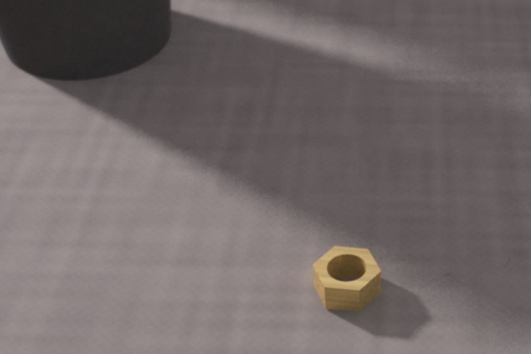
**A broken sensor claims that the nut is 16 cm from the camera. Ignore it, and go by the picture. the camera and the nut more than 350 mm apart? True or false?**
False

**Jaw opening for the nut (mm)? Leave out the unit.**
14

